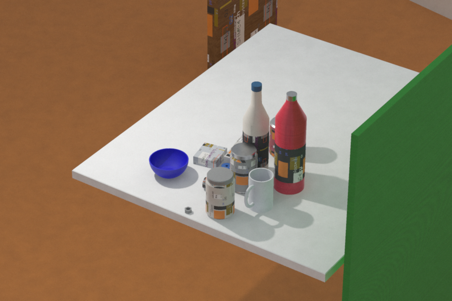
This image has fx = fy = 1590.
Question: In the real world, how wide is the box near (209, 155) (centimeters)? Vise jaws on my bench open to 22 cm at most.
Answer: 8 cm wide.

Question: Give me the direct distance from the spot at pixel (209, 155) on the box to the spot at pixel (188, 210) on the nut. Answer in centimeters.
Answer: That's roughly 25 cm.

